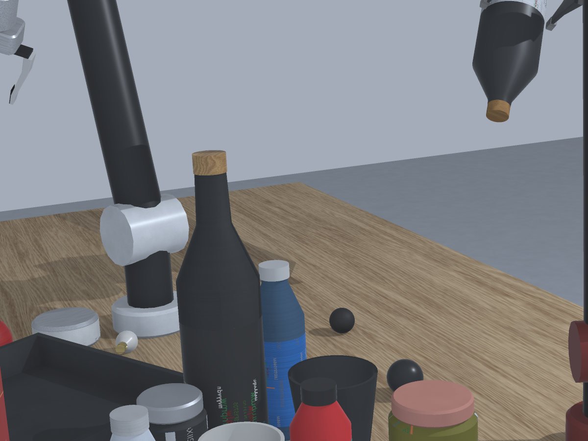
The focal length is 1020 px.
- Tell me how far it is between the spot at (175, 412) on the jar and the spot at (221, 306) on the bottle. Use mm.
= 99
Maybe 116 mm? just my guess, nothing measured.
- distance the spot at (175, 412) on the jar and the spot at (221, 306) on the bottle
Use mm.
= 99
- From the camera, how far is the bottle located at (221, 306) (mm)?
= 893
